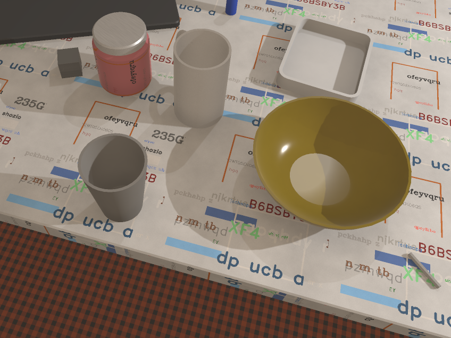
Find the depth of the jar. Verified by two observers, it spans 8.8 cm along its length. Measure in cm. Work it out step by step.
Actual size: about 8.8 cm, as given
Endpoints: (118, 12), (124, 96)
Apparent size = sqrt((124 - 118)^2 + (96 - 12)^2) = 84 px
Focal length: about 460 px
Depth = focal length * actual size / apparent size = 460 * 8.8 / 84 = 48.2 cm
